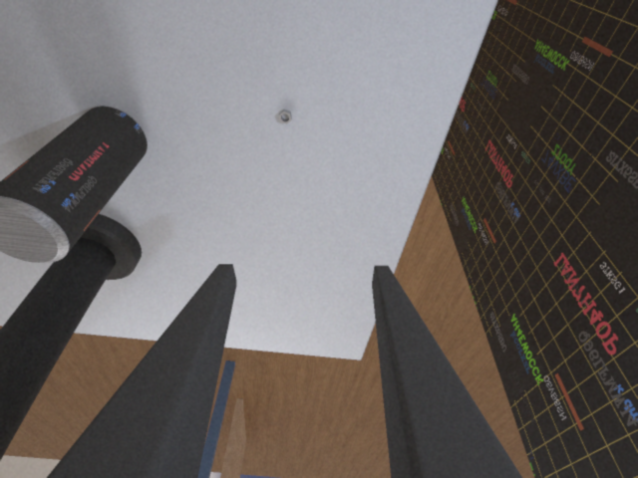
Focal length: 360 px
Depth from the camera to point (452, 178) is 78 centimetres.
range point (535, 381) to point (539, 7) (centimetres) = 52.6
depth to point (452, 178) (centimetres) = 78
